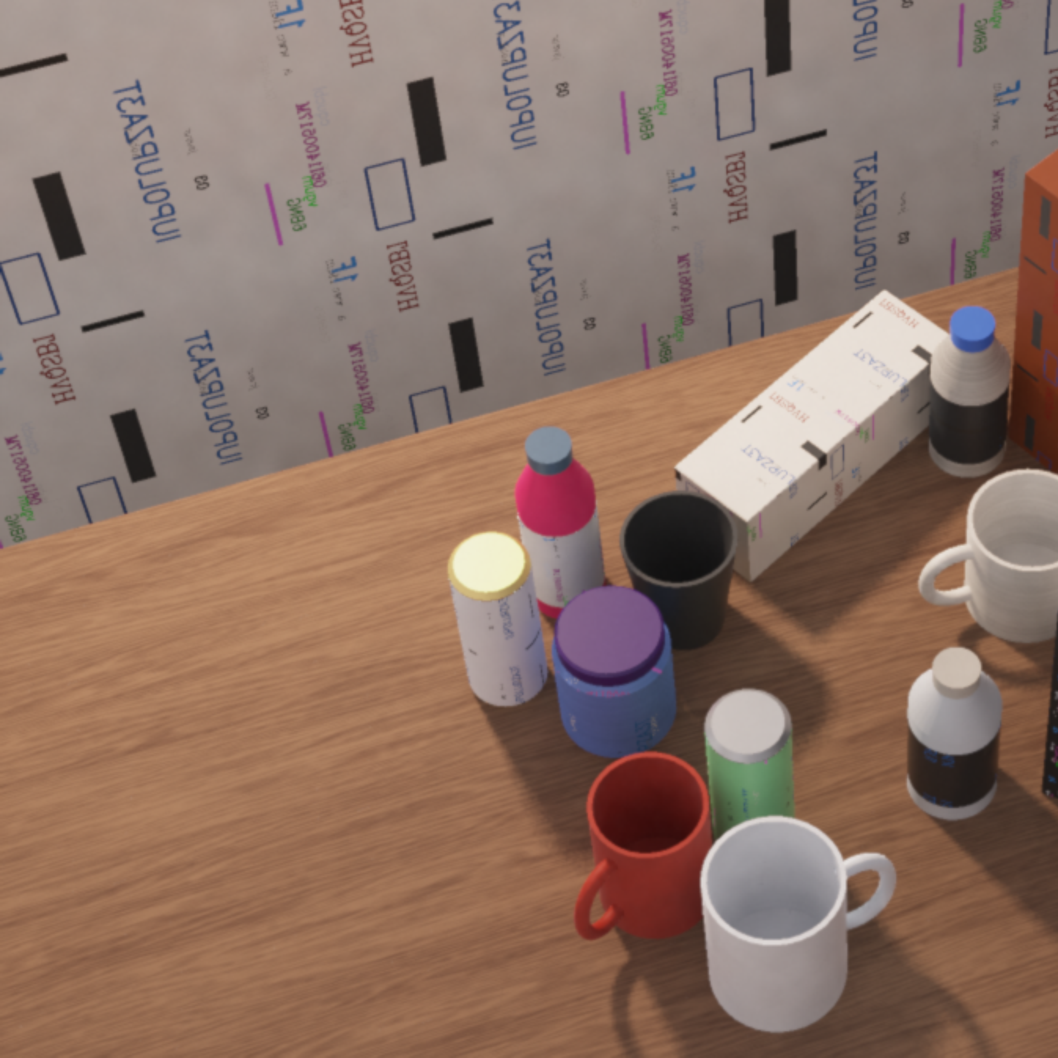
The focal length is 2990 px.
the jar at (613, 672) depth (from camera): 1.89m.
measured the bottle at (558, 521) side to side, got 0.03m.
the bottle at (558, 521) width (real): 0.03m.
